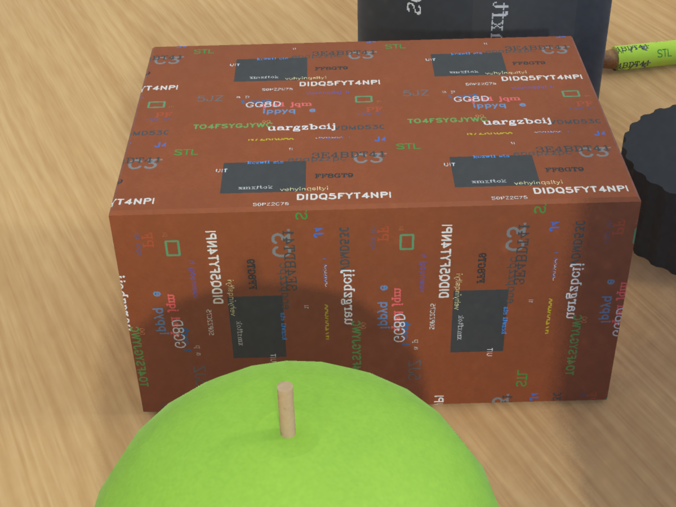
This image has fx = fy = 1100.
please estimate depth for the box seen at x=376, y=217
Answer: 244 mm.
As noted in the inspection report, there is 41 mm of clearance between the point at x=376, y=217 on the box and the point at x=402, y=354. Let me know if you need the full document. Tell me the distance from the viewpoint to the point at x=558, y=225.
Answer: 244 mm.
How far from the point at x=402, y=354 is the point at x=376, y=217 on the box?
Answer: 41 mm.
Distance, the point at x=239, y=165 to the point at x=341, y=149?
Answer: 24 mm.
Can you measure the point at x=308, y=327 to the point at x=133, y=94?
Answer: 181 mm.
